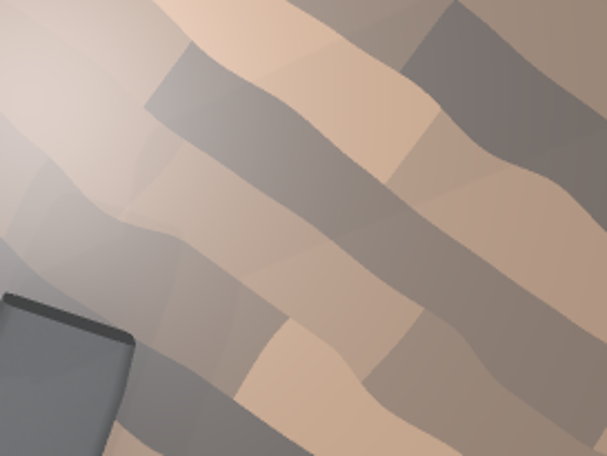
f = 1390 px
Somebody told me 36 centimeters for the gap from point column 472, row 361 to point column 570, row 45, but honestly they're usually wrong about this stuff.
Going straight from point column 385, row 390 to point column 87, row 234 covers 4.3 centimeters.
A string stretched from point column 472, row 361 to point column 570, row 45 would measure 4.1 centimeters.
